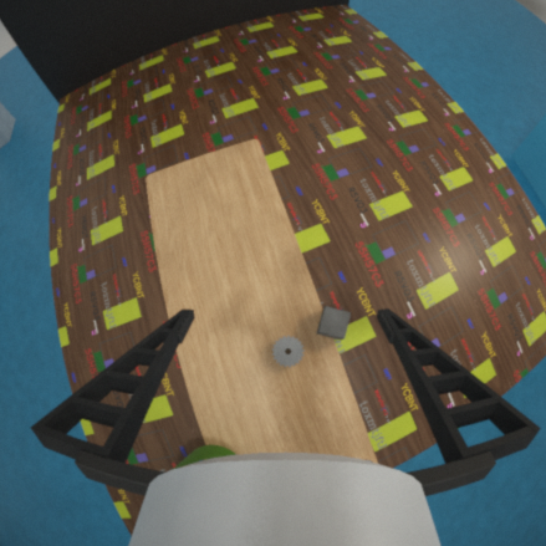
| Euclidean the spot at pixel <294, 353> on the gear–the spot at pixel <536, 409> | 1290 mm |
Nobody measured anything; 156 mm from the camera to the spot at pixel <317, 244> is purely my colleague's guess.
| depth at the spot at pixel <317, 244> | 455 mm |
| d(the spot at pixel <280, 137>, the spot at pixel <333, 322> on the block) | 345 mm |
